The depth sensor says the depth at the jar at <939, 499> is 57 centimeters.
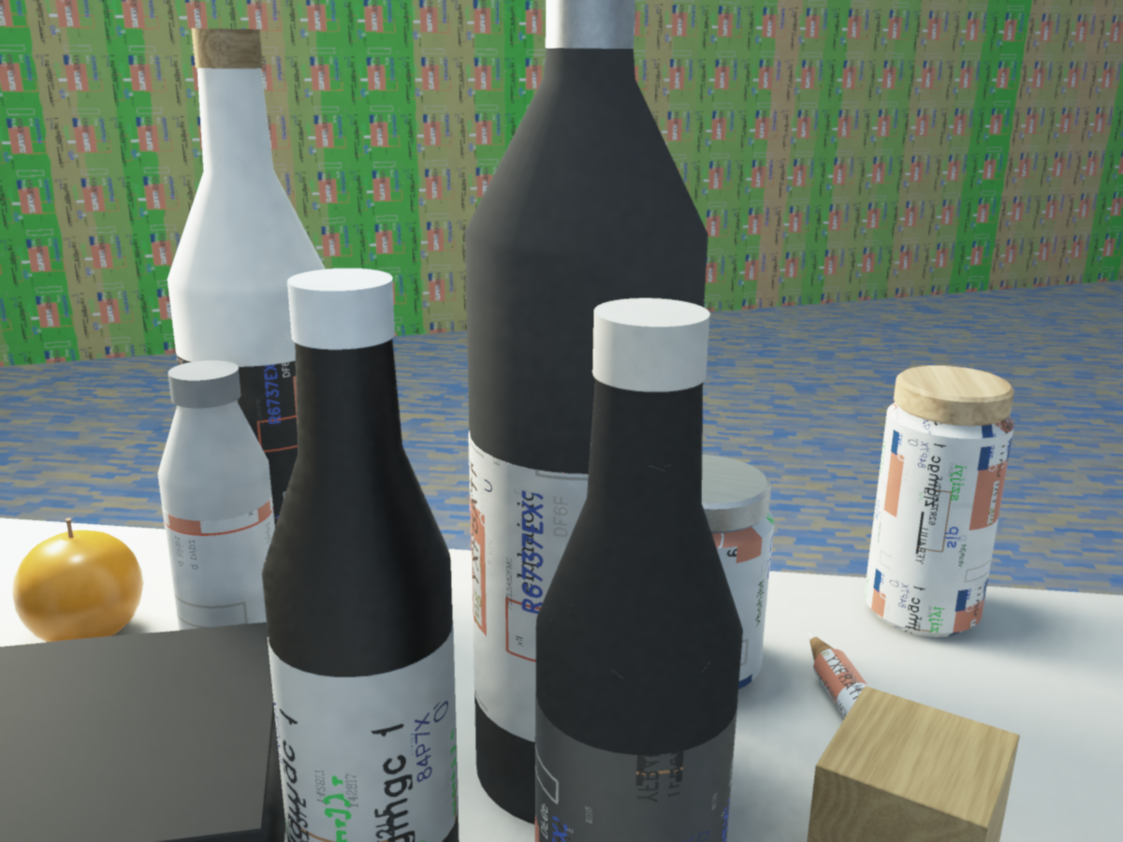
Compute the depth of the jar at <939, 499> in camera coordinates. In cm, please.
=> 57
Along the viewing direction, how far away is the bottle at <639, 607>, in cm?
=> 30
